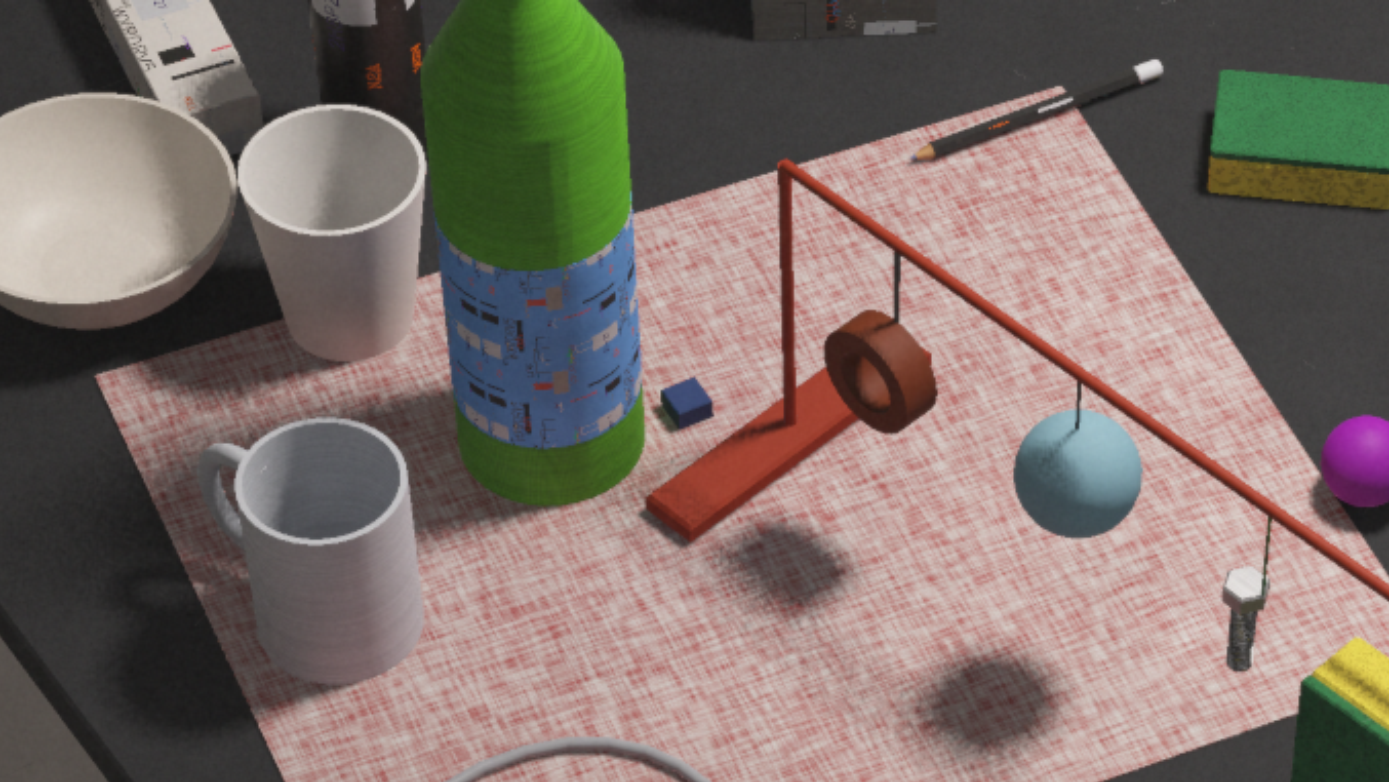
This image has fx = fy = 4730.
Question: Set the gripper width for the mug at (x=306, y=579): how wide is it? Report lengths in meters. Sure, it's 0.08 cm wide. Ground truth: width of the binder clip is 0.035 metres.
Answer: 0.08 cm can't be right. It looks like about 0.08 metres.

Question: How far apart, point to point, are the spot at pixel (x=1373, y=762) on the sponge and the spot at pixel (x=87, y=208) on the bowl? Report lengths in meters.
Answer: 0.75 metres

